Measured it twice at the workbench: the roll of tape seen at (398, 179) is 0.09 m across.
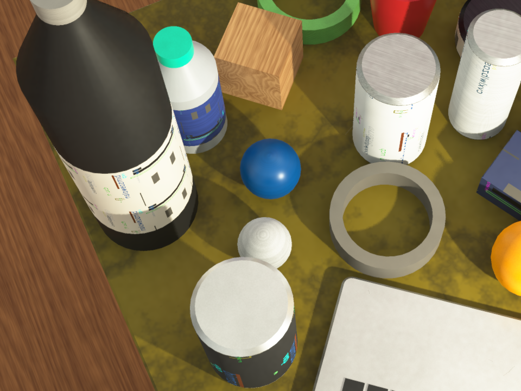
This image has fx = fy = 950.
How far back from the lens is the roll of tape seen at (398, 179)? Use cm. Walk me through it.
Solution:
True span = 9.0 cm (from the question)
Edge pixels: (329, 220), (445, 220)
Apparent span = 445 - 329 = 116 px
Depth = focal length * true span / apparent span = 950 * 9.0 / 116 = 73.7 cm
